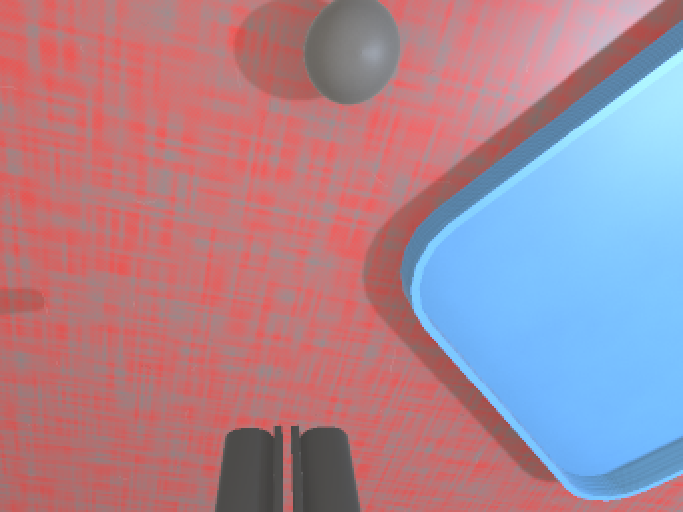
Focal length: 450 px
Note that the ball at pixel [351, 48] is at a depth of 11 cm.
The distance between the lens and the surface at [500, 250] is 16.2 cm.
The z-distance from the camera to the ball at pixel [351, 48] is 11 cm.
